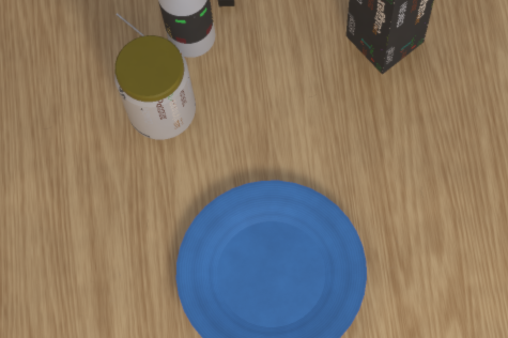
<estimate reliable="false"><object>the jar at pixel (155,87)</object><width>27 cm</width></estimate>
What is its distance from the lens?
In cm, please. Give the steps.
Physical size: about 8.0 cm
Endpoints: (121, 96), (189, 78)
Apparent size = sqrt((189 - 121)^2 + (96 - 78)^2) = 70 px
Focal length: about 1140 px
Depth = focal length * physical size / apparent size = 1140 * 8.0 / 70 = 130.3 cm
